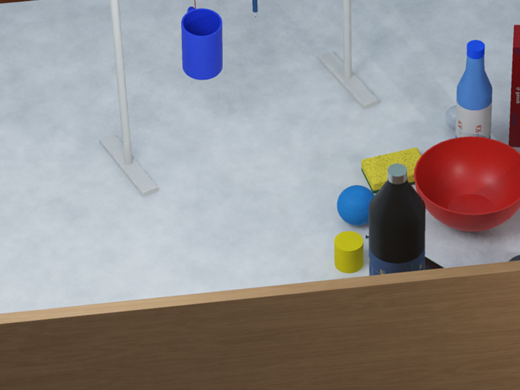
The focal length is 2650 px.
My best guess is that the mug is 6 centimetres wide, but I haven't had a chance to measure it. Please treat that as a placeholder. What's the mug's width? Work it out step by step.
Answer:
Distance from the camera ≈ 437.1 cm
Edges: (181, 43), (222, 43)
Apparent size = 222 − 181 = 41 px
Real size = distance from the camera × apparent size / focal length = 437.1 × 41 / 2650 = 6.8 cm
